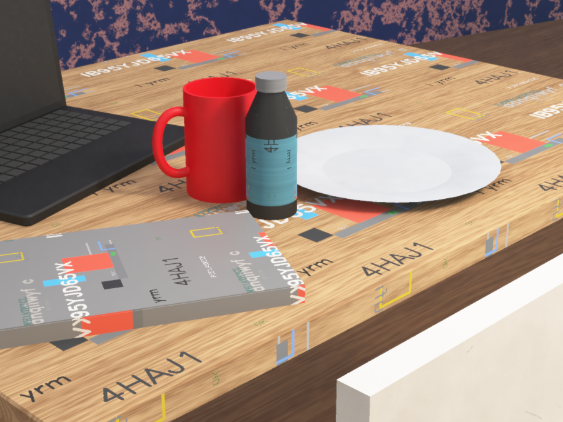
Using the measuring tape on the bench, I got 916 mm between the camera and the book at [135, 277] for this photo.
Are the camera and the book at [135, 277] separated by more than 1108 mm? No
